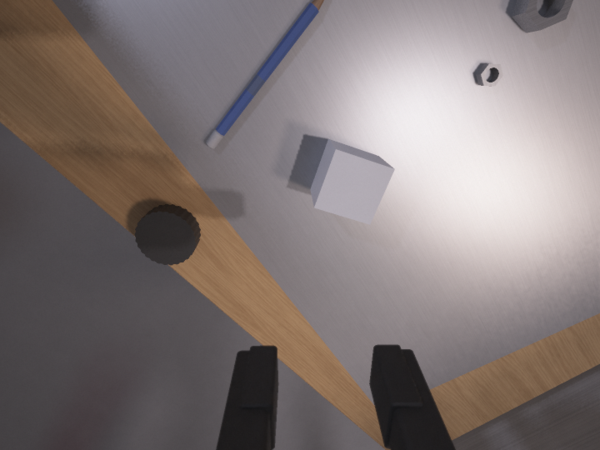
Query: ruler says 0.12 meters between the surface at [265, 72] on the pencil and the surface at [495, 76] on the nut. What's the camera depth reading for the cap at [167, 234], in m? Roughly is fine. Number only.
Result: 0.19
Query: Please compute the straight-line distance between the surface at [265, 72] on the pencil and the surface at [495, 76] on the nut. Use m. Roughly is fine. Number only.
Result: 0.12
